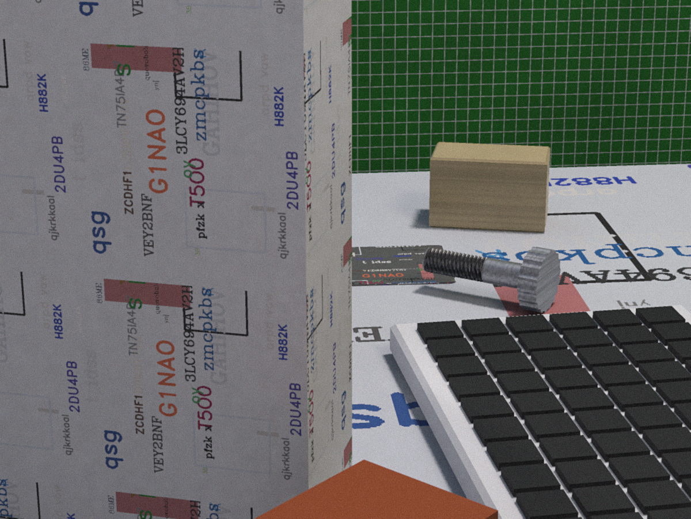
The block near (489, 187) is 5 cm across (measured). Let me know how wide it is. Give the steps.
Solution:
Real span = 5.0 cm (given)
There's nothing to calculate: the width is 5.0 cm.
